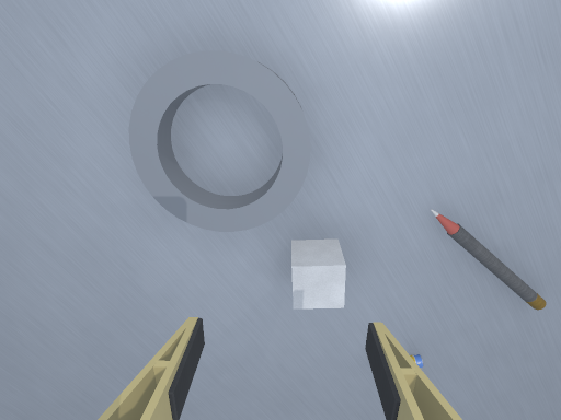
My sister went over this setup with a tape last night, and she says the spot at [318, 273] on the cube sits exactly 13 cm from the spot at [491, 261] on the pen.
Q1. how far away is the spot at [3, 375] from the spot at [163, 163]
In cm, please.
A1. approximately 29.5 cm

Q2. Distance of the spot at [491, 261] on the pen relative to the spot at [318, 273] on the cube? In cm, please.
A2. 13 cm

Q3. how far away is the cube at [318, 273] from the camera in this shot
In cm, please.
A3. approximately 20.4 cm

